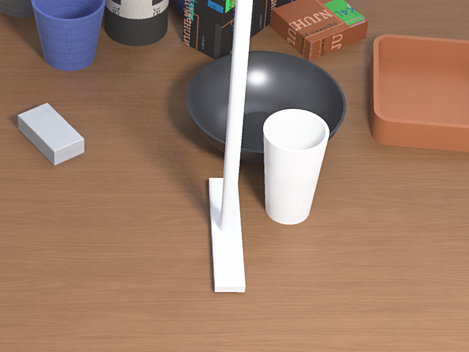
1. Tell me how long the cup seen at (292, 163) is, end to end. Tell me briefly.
Around 0.12 meters long.
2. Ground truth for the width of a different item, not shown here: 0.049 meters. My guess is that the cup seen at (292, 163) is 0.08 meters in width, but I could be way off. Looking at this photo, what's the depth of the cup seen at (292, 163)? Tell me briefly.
1.65 meters.
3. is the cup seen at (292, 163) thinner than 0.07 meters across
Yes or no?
yes
